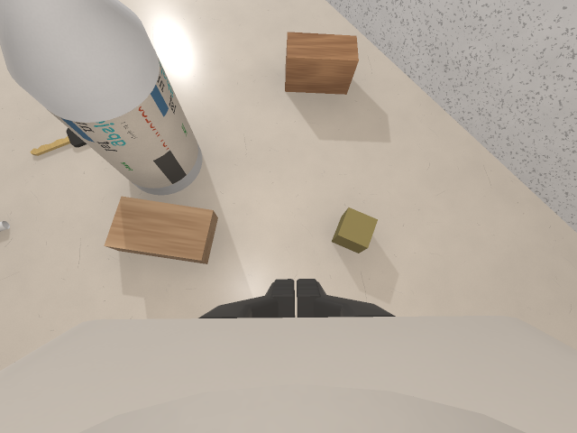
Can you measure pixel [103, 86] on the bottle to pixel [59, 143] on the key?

6.2 inches

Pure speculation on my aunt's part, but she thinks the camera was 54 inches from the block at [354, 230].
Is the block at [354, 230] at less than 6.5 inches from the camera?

no

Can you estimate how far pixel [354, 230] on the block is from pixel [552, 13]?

15.9 inches

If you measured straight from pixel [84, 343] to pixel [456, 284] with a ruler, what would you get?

9.5 inches

